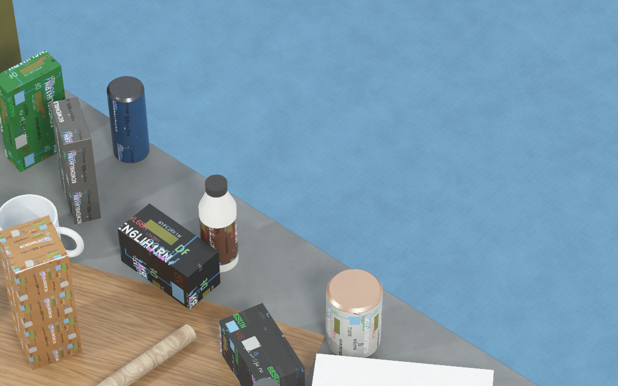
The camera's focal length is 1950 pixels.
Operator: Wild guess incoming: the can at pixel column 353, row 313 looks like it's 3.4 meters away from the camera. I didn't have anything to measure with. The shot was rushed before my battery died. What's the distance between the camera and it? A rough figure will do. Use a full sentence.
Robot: The depth of the can at pixel column 353, row 313 is 2.5 meters.
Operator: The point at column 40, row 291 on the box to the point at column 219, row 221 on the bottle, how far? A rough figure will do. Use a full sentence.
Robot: Taking depth into account, the point at column 40, row 291 on the box and the point at column 219, row 221 on the bottle are 0.3 meters apart.
